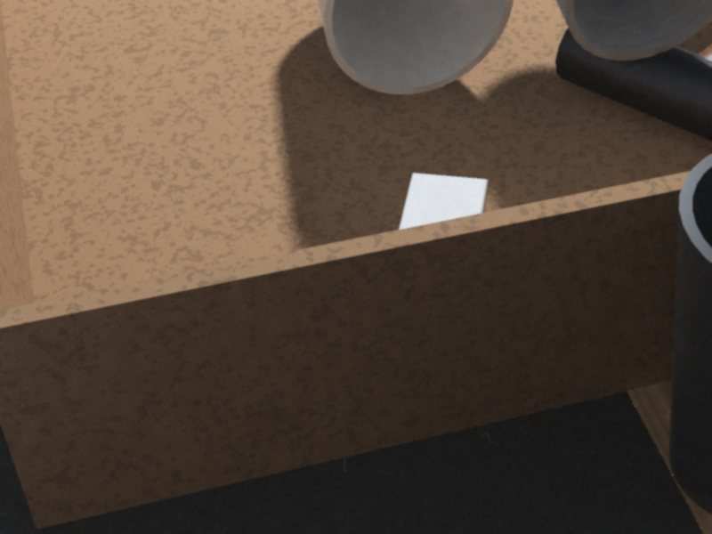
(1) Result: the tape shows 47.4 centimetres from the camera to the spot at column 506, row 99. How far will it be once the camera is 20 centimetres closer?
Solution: 27.4 centimetres
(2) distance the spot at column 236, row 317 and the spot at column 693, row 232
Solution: 11.1 centimetres
